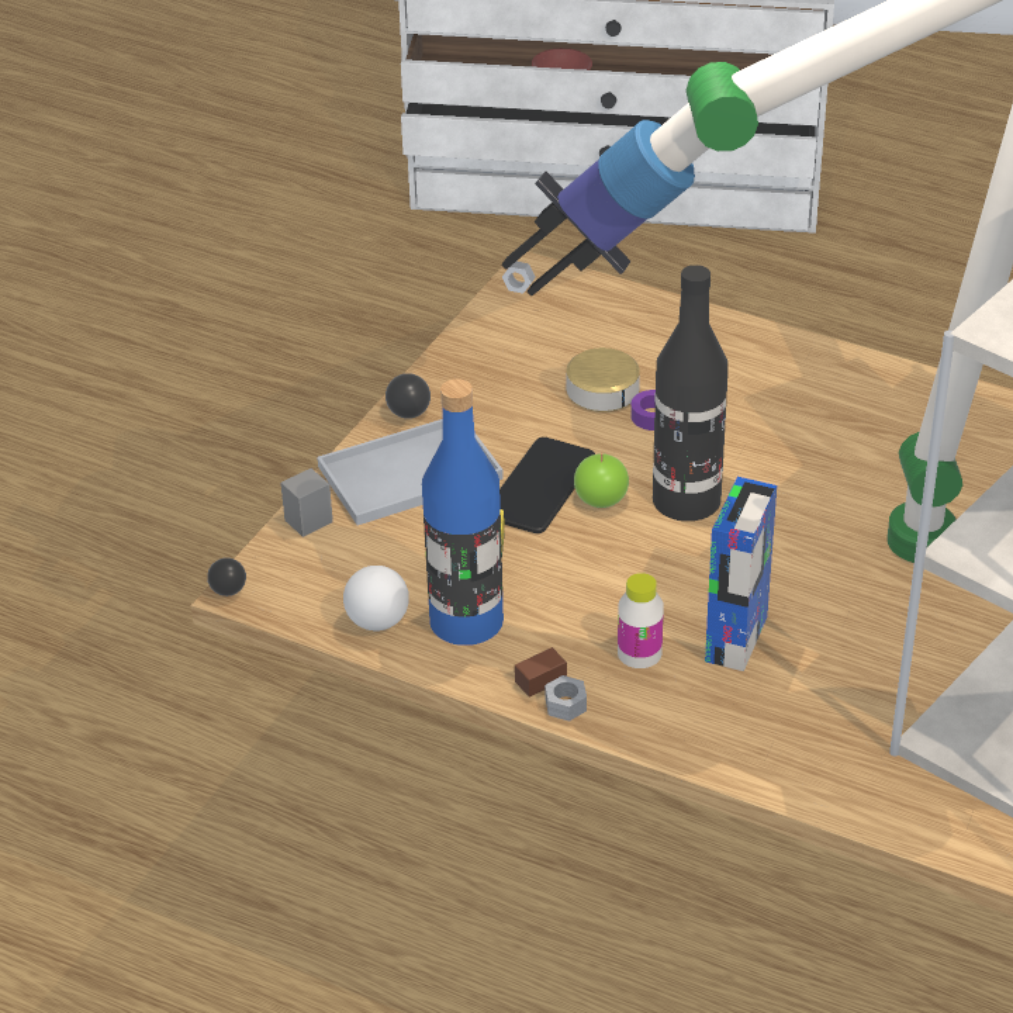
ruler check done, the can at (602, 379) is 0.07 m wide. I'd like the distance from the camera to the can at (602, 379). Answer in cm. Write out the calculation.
Actual size = 7.0 cm (from the question)
Edges: (567, 379), (639, 379)
Size in pixels = 639 - 567 = 72 px
Focal length ≈ 2250 px
Distance = focal length * actual size / size in pixels = 2250 * 7.0 / 72 = 218.8 cm
